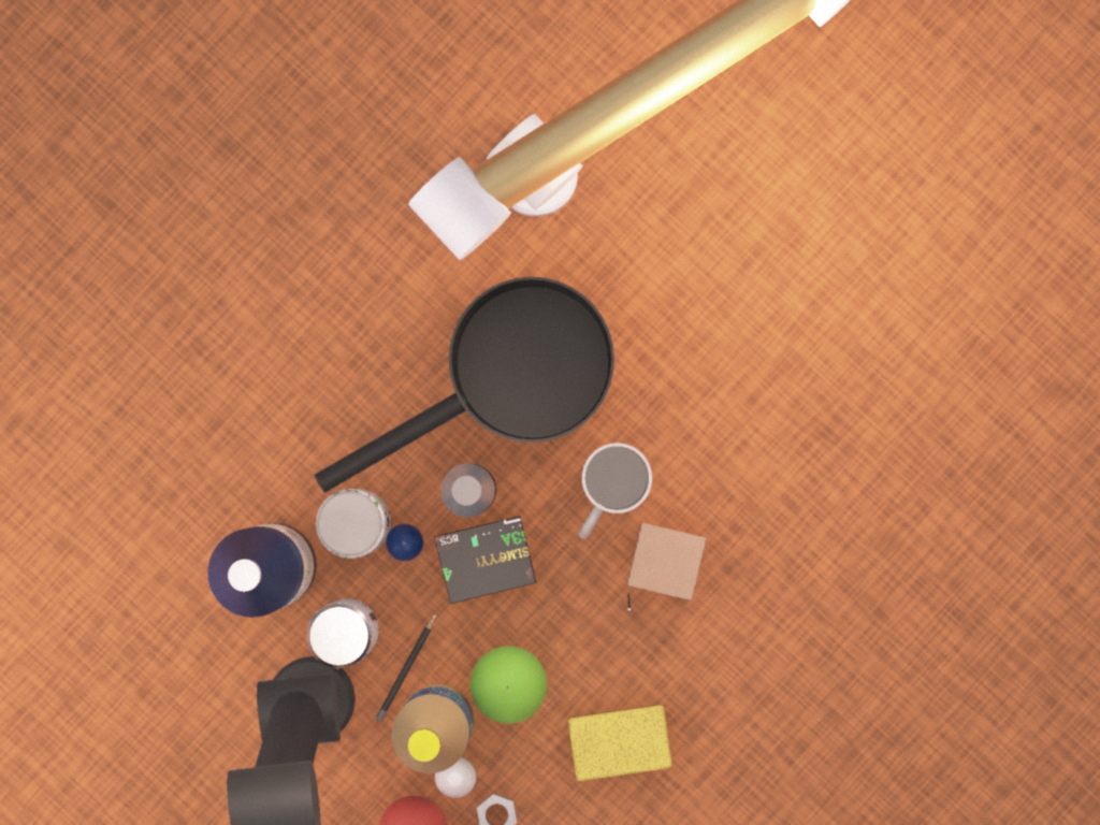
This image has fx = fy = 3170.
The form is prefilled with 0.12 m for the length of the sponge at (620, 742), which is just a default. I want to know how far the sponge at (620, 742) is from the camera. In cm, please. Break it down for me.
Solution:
Physical size: about 10.0 cm
Endpoints: (573, 749), (668, 735)
Size in pixels = sqrt((668 - 573)^2 + (749 - 735)^2) = 96 px
Distance = focal length * physical size / size in pixels = 3170 * 10.0 / 96 = 330.2 cm
